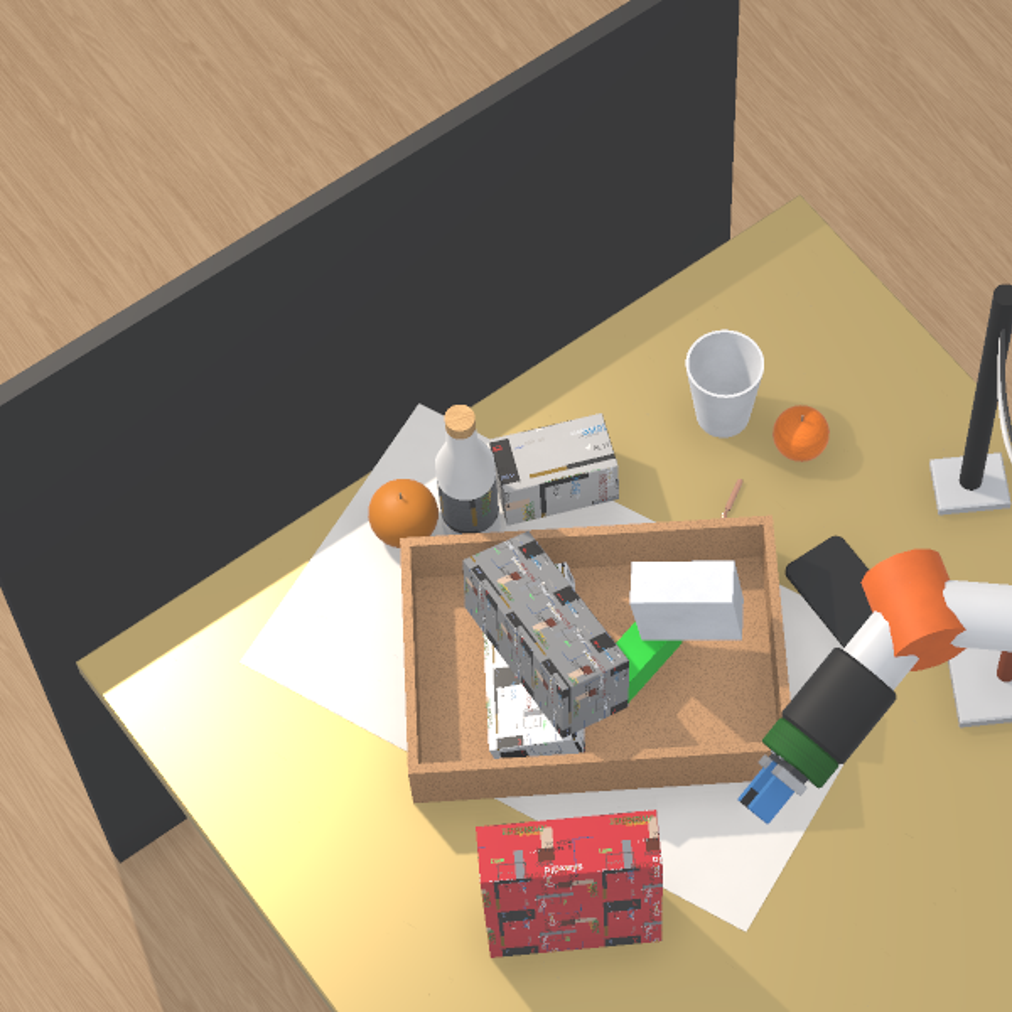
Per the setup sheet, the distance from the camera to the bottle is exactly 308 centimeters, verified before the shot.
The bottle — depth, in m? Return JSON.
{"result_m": 3.08}
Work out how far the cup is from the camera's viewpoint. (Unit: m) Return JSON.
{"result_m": 3.28}
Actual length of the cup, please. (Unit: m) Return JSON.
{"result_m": 0.11}
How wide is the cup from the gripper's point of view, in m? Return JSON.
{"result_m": 0.07}
